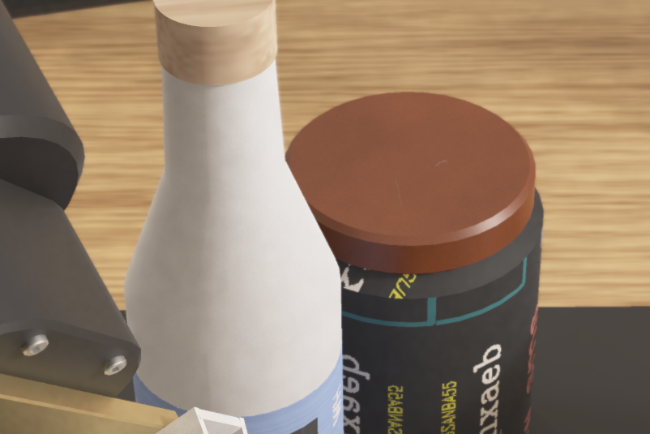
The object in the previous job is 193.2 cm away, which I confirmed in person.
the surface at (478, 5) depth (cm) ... 219
